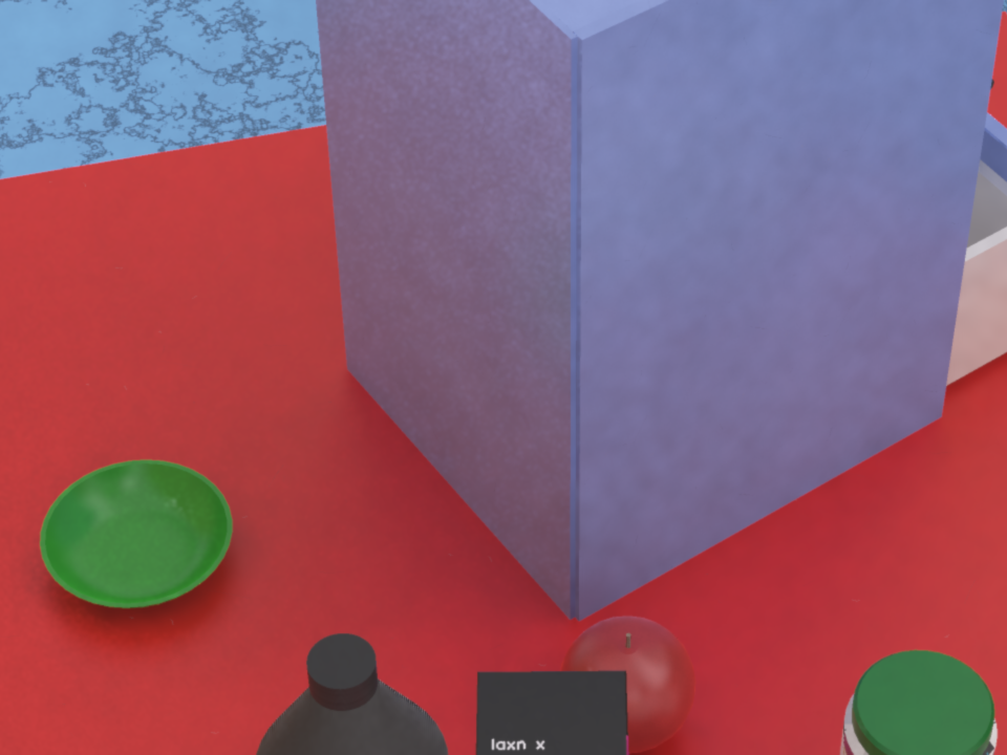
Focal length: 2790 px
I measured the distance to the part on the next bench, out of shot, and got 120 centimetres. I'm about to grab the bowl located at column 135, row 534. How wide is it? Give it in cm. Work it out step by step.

Distance from the camera ≈ 162.1 cm
Edges: (41, 533), (231, 533)
Size in pixels = 231 - 41 = 190 px
Physical size = distance from the camera · size in pixels / focal length = 162.1 · 190 / 2790 = 11.0 cm
